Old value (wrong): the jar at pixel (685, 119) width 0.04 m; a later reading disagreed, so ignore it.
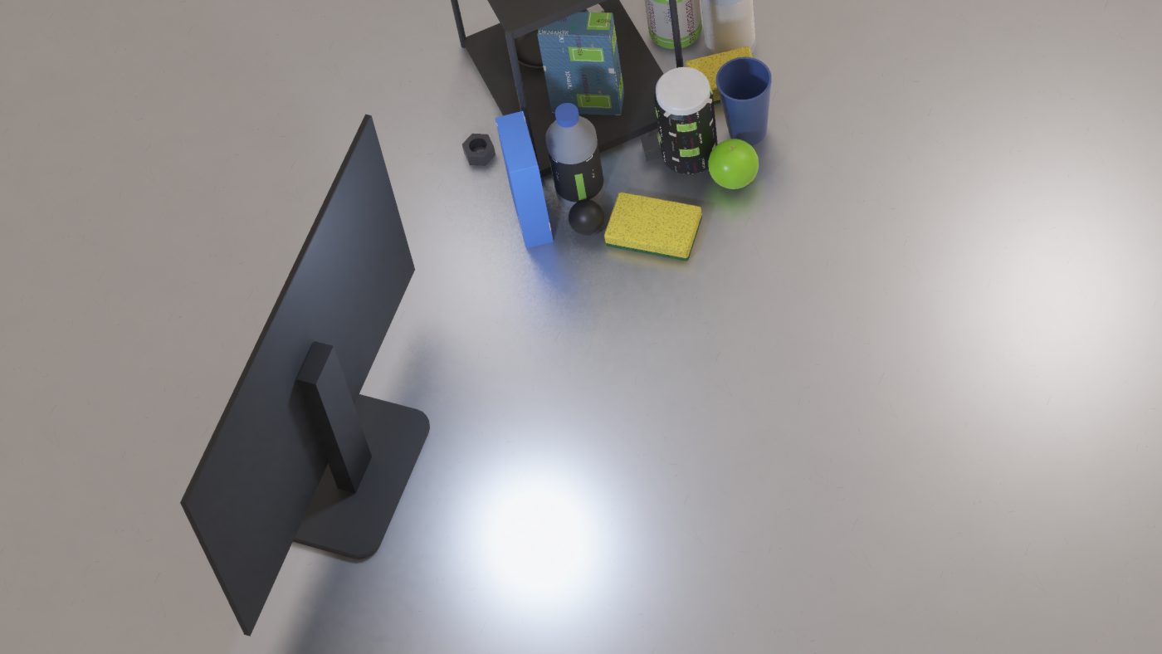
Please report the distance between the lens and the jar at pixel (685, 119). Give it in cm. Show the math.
Real size ≈ 7.5 cm
Edge pixels: (657, 123), (714, 117)
Size in pixels = √((714 - 657)² + (123 - 117)²) = 57 px
Focal length ≈ 2660 px
Depth = focal length · real size / size in pixels = 2660 · 7.5 / 57 = 350.0 cm
